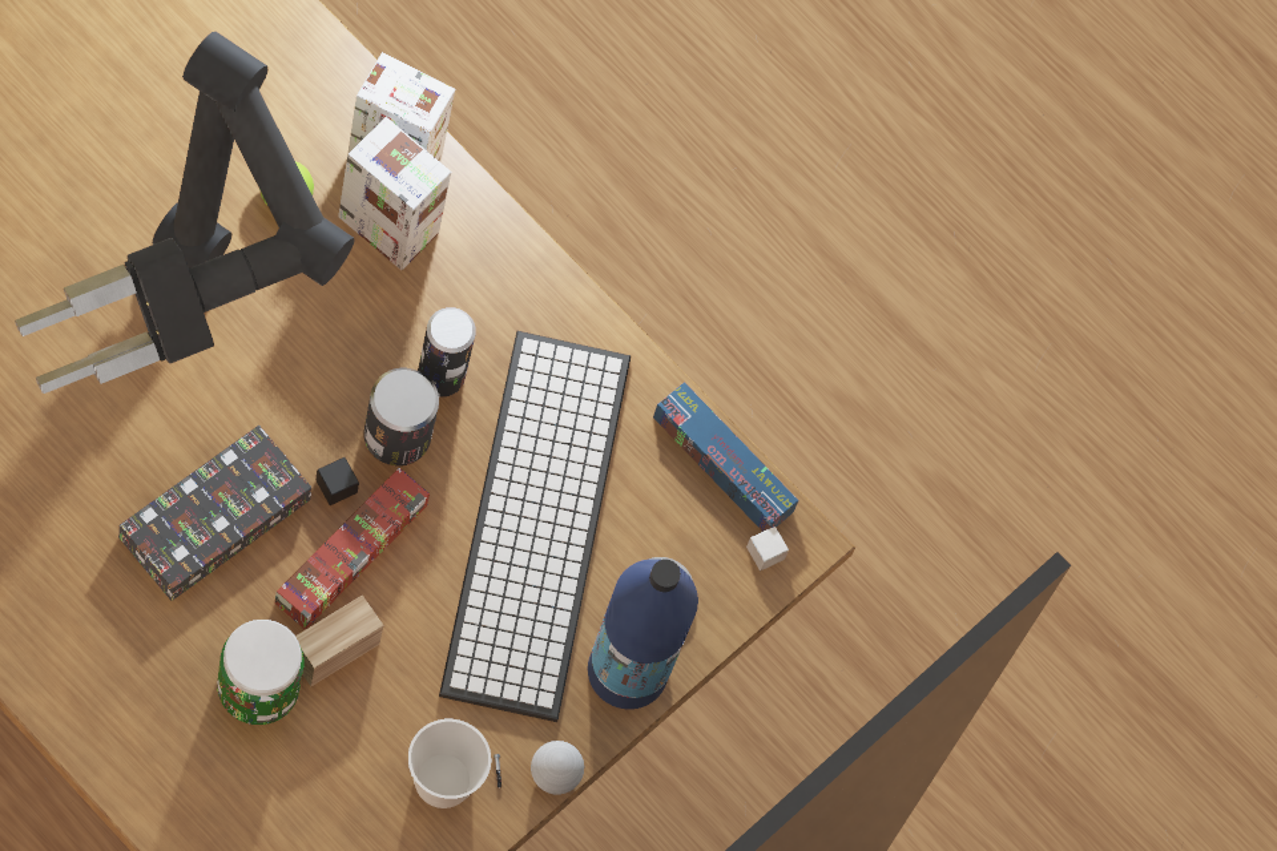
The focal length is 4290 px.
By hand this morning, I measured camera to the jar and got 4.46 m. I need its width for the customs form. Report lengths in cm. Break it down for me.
Distance from the camera ≈ 446.0 cm (from the question)
Endpoints: (220, 667), (300, 677)
Size in the image = √((300 - 220)² + (677 - 667)²) = 81 px
Real size = distance from the camera · size in the image / focal length = 446.0 · 81 / 4290 = 8.4 cm
